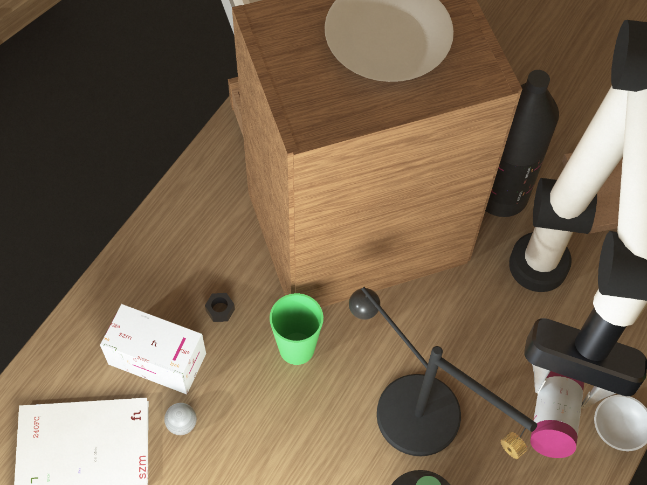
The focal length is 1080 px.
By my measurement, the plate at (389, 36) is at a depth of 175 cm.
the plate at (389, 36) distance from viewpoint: 175 cm
